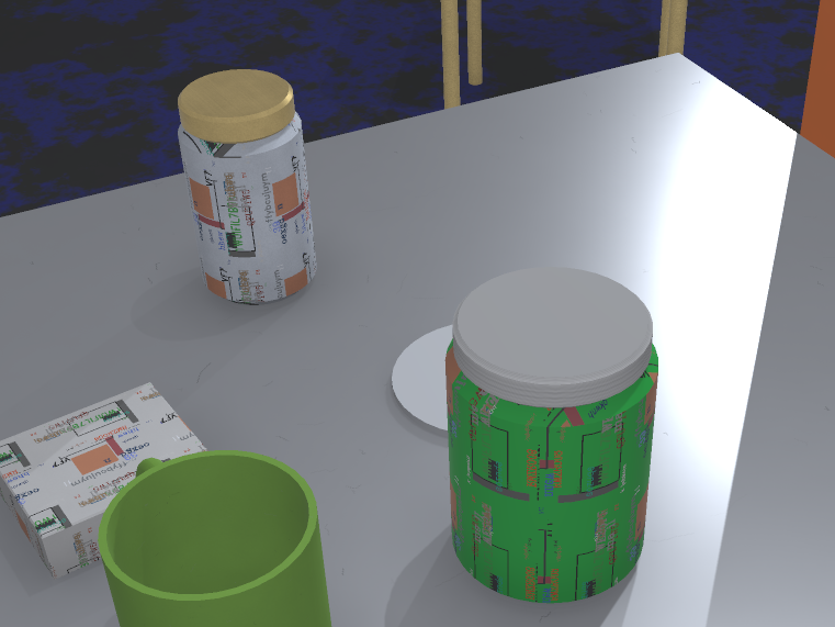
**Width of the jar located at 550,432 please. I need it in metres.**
~0.083 metres

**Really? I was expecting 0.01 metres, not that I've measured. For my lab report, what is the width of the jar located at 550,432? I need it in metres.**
~0.083 metres

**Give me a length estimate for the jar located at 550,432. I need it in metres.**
~0.142 metres

